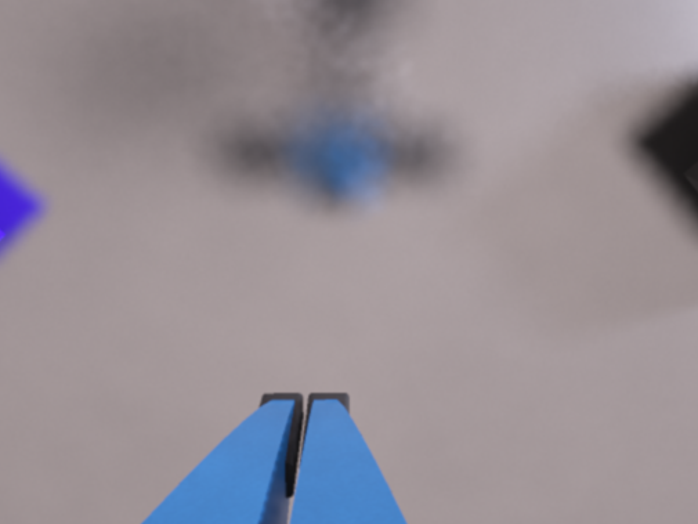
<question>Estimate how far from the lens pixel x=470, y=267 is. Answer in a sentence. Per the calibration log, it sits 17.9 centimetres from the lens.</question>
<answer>It's 17.9 centimetres, as stated.</answer>
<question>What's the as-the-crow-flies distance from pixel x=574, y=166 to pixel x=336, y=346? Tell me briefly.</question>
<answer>7.9 centimetres</answer>
